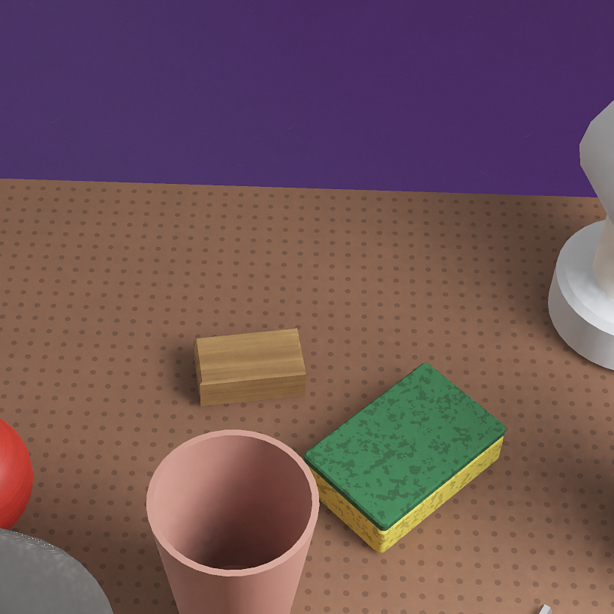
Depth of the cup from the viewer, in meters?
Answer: I'd estimate 0.671 meters.
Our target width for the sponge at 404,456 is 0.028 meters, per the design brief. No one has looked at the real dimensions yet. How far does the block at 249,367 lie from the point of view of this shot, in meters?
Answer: Close to 0.745 meters.
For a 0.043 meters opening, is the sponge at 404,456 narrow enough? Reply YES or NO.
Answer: NO.
